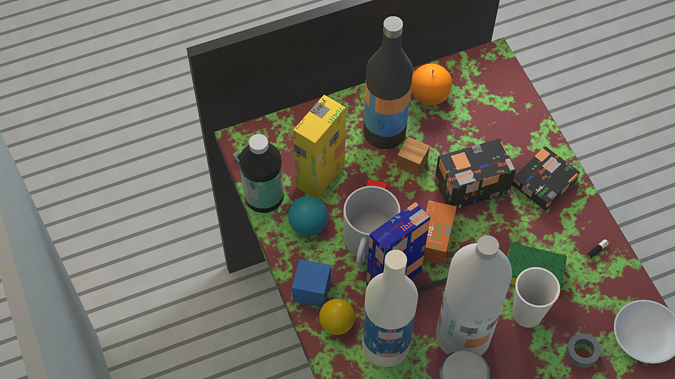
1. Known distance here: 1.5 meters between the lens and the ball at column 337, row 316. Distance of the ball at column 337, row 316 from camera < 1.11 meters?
No
